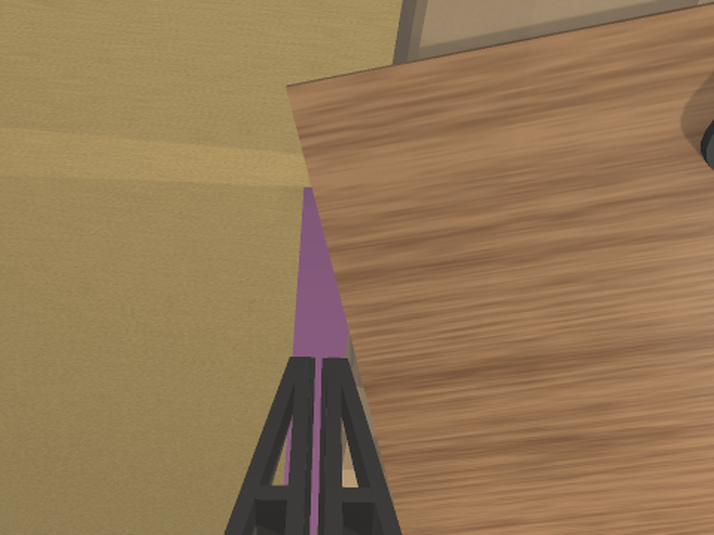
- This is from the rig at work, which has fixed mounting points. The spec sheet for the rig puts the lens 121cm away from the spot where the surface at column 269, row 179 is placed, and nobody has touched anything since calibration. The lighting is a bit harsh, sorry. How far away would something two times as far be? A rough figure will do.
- Going by the figure you gave, it's 242cm.
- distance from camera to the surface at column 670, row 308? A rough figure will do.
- The depth is 22cm.
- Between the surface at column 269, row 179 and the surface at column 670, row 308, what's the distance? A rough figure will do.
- It comes to 103cm.
